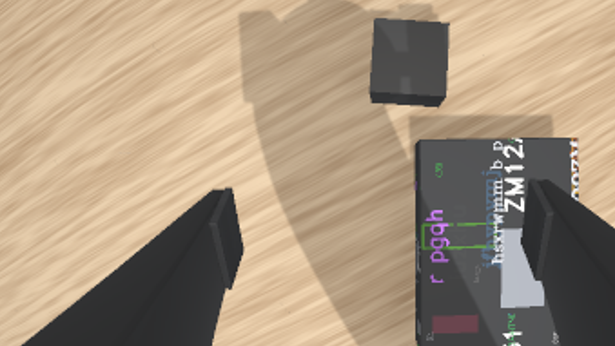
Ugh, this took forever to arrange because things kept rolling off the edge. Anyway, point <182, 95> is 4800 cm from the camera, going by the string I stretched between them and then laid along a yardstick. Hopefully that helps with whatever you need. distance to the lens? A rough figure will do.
About 41 cm, going by the photo. Is 4800 cm a typo?
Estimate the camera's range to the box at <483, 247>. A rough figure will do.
around 32 cm
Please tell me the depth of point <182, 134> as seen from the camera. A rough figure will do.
around 41 cm
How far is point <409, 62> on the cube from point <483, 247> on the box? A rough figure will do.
around 13 cm
